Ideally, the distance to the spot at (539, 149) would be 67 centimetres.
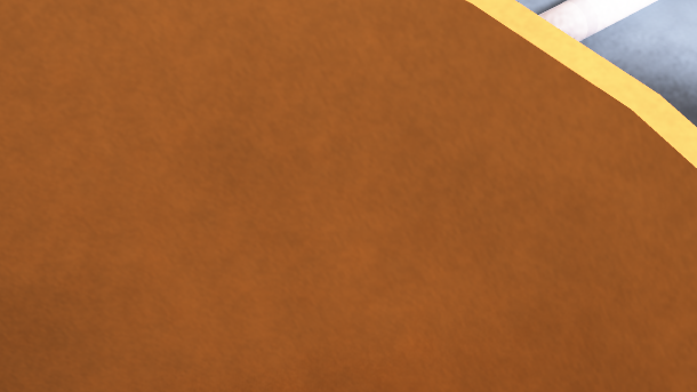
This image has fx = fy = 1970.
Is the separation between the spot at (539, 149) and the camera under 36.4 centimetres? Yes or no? Yes.
